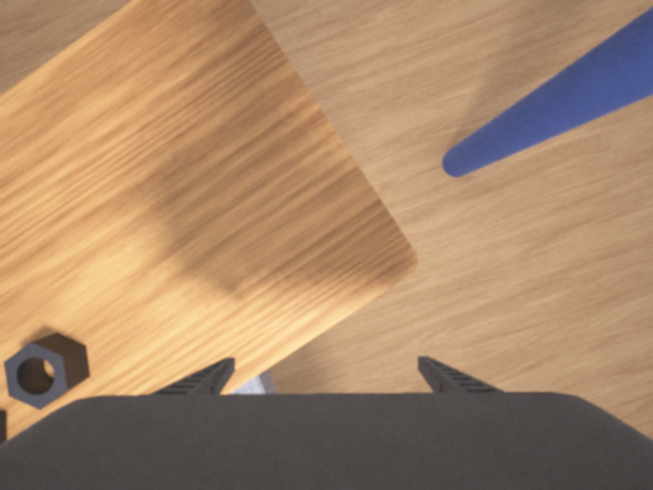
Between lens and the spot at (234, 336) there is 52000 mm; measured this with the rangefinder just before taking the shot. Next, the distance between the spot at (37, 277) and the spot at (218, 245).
Around 128 mm.
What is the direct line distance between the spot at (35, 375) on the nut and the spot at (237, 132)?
Around 213 mm.
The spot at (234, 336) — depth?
Roughly 227 mm. The 52000 mm figure must have the wrong number or unit.
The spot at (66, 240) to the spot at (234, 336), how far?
Around 132 mm.
